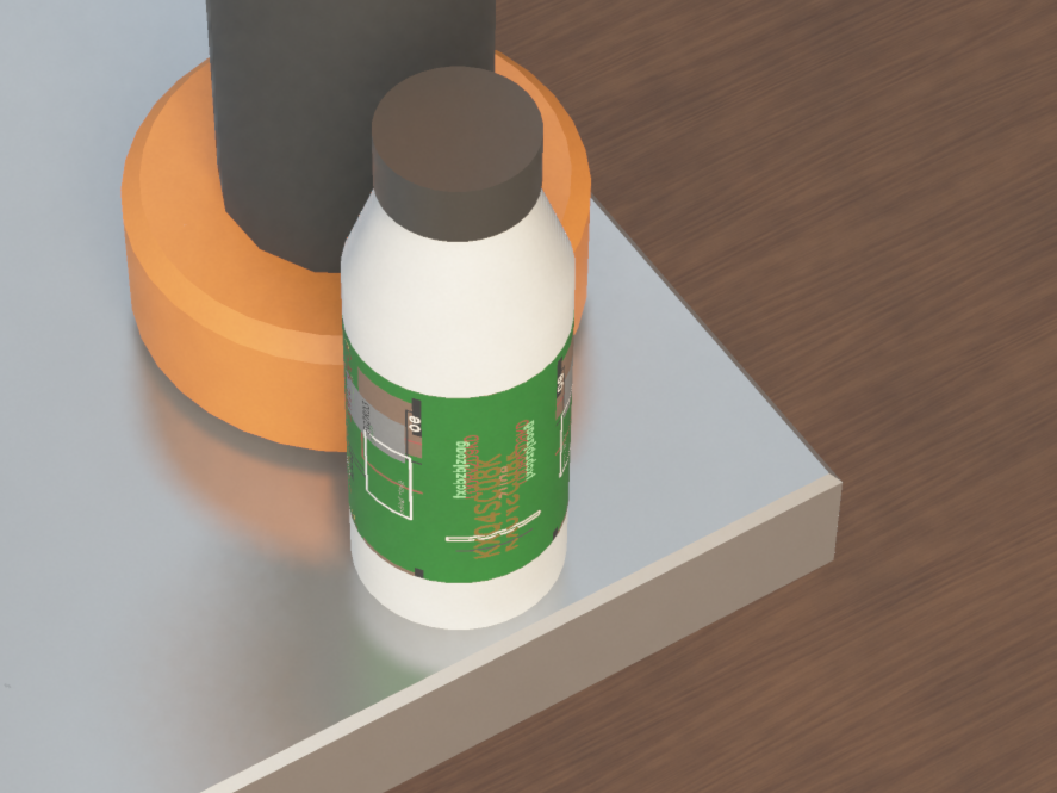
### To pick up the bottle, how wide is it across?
4.2 centimetres

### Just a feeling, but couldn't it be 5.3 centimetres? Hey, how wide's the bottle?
4.2 centimetres

